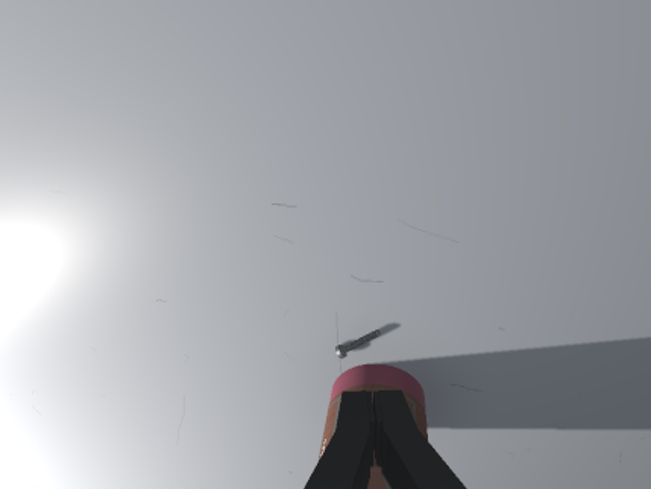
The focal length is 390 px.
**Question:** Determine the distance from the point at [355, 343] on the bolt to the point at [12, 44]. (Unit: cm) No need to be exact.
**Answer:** 20

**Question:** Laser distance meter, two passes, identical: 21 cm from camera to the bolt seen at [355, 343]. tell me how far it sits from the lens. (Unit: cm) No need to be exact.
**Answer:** 21

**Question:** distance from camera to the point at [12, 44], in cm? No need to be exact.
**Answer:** 17

